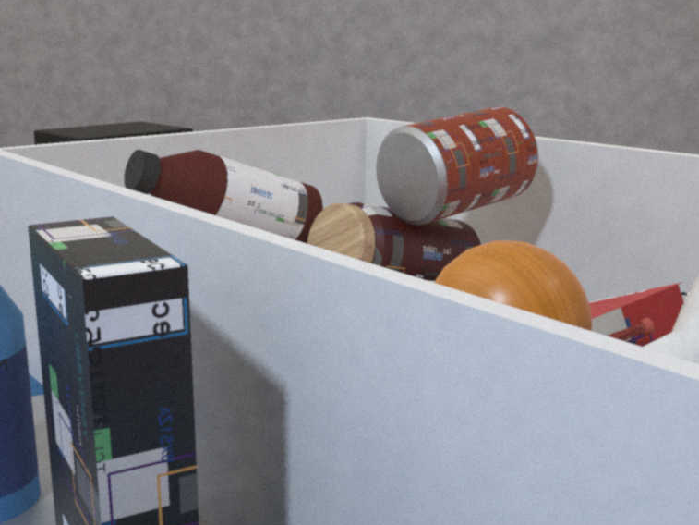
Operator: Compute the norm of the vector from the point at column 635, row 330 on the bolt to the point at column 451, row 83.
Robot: It's about 3159 mm.
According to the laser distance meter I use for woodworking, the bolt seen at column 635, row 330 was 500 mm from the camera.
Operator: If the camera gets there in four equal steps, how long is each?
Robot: Going by the figure you gave, it's 125 mm.
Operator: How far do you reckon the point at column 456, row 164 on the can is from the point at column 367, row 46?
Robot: 3118 mm
